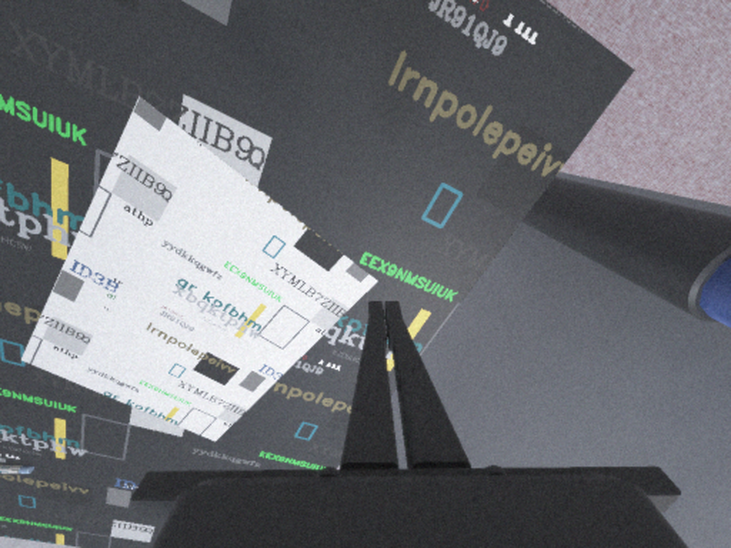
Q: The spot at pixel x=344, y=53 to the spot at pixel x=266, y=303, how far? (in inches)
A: roughly 7.8 inches
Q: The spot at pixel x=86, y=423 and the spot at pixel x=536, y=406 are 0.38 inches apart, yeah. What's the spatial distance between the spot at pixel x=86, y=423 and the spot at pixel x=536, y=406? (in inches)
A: Roughly 24.4 inches. The 0.38 inches figure must have the wrong number or unit.
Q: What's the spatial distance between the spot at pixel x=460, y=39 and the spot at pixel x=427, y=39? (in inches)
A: roughly 0.8 inches
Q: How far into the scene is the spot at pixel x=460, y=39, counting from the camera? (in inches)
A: roughly 6.8 inches
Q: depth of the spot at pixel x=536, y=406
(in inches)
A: roughly 18.1 inches
